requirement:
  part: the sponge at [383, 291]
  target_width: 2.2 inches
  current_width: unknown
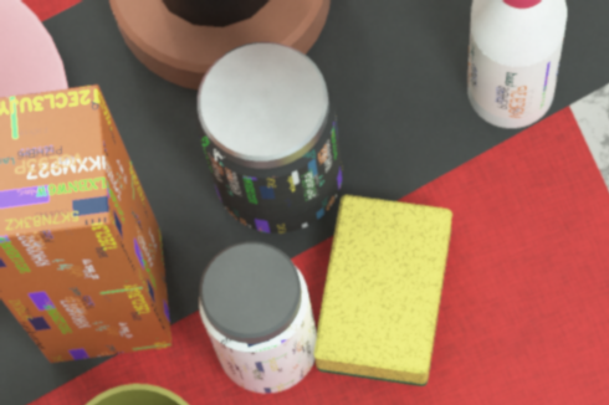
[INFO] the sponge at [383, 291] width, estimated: 2.6 inches.
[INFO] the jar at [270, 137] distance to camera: 37.4 inches.
